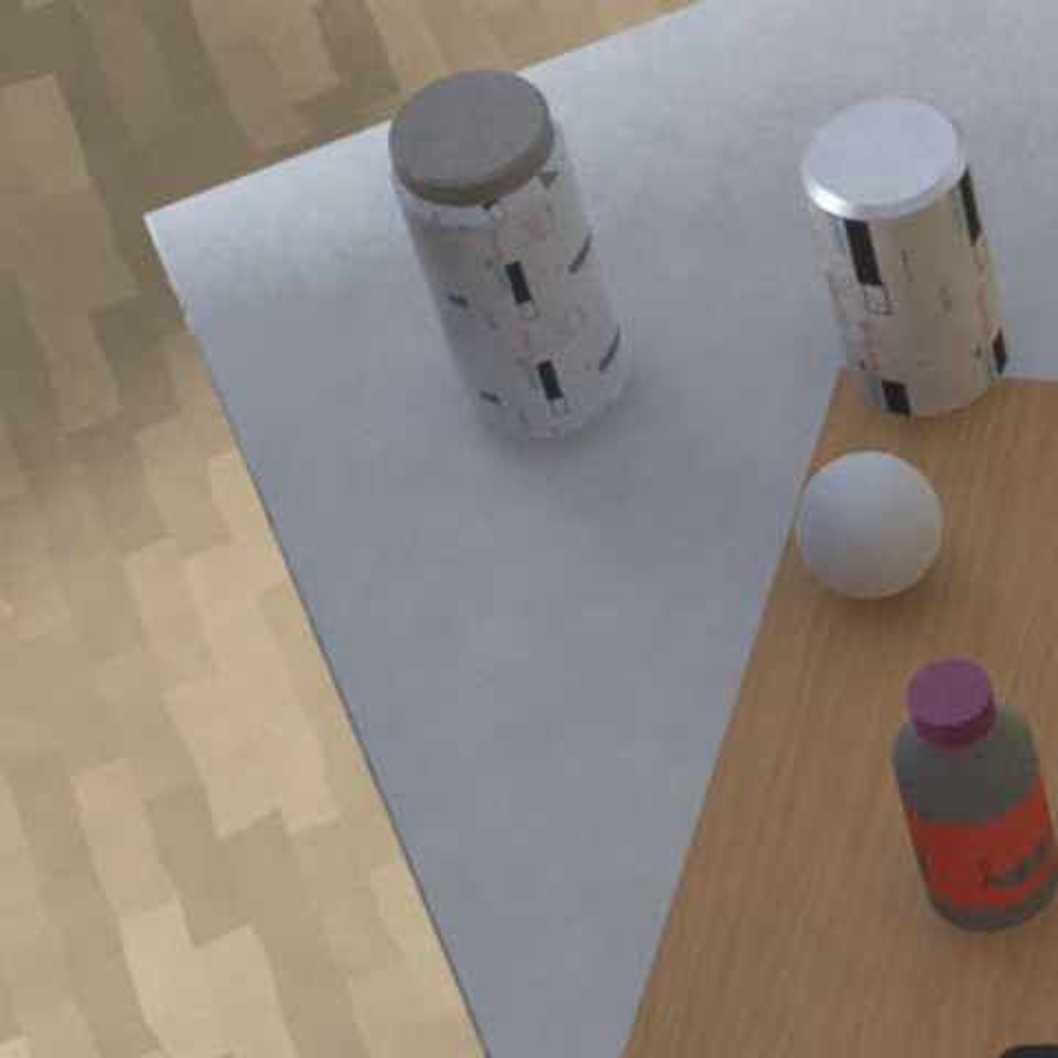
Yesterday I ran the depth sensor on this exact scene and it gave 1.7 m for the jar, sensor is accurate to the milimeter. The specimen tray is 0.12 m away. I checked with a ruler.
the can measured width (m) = 0.06
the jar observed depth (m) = 1.7
